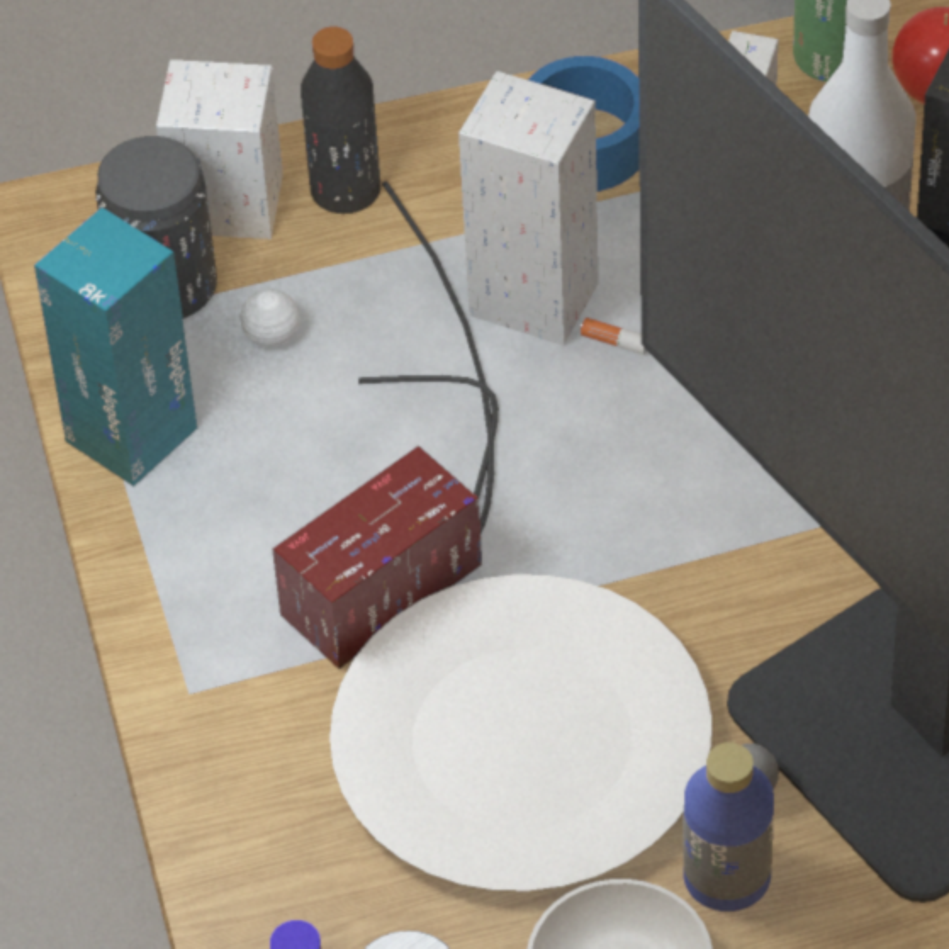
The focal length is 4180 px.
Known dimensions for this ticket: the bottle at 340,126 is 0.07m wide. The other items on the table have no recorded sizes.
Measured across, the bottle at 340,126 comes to 0.07m.
